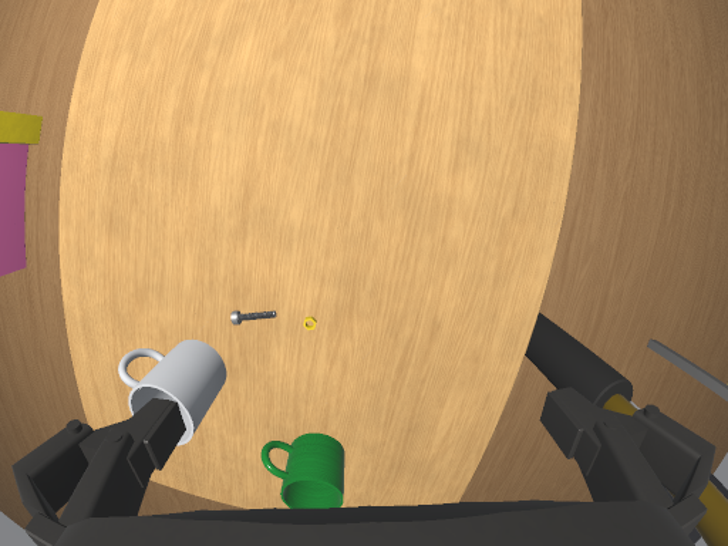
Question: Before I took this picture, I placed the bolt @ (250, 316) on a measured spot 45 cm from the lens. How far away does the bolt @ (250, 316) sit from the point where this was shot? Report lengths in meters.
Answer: 0.45

